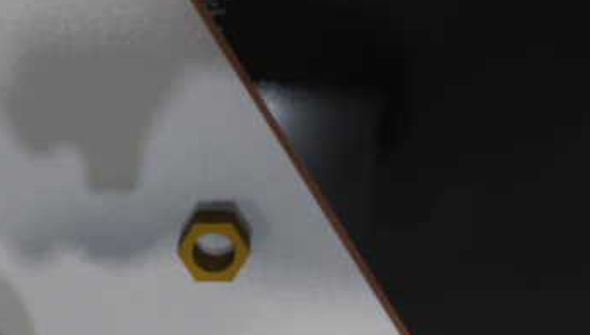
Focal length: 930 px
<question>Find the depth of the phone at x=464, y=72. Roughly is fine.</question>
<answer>The depth is 17 centimetres.</answer>
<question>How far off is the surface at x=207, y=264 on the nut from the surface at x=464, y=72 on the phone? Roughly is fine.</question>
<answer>Around 6 centimetres.</answer>
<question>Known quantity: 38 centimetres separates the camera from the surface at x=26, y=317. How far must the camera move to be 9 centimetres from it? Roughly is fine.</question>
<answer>That would be 29 centimetres.</answer>
